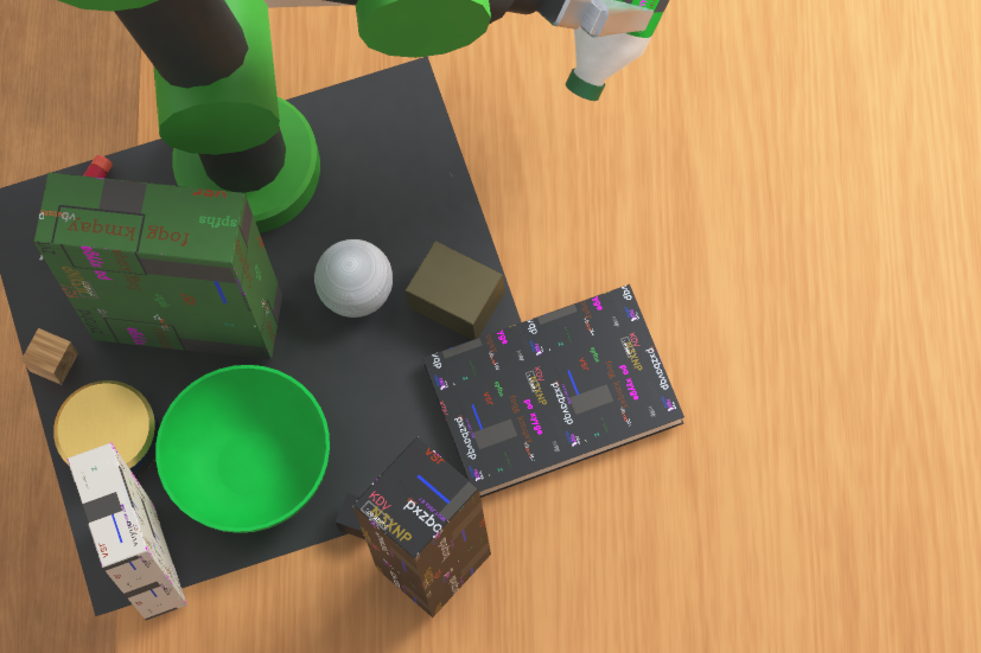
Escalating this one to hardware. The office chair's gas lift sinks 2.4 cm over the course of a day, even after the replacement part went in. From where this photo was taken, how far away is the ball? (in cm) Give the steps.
Physical size ≈ 6.5 cm
Opposite edges: (314, 278), (392, 278)
Size in the image = 392 - 314 = 78 px
Focal length ≈ 2360 px
Depth = focal length · physical size / size in the image = 2360 · 6.5 / 78 = 196.7 cm
